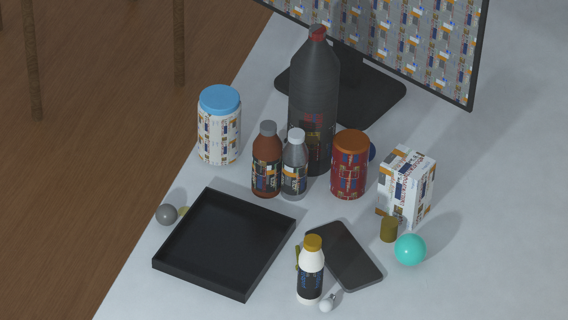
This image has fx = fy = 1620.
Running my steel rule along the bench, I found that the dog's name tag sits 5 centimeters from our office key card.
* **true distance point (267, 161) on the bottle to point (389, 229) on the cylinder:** 25 centimeters
